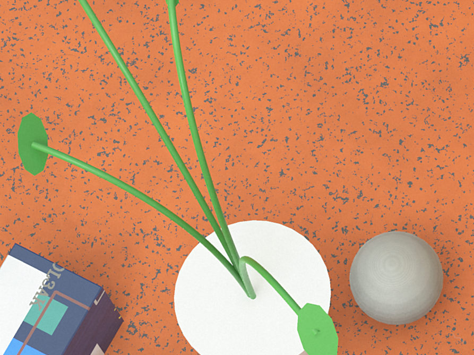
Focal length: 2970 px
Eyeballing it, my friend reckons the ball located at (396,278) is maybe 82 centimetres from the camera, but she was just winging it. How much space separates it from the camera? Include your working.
Physical size ≈ 5.6 cm
Opposite edges: (354, 257), (438, 299)
Apparent size = √((438 − 354)² + (299 − 257)²) = 94 px
Distance = focal length × physical size / apparent size = 2970 × 5.6 / 94 = 176.9 cm
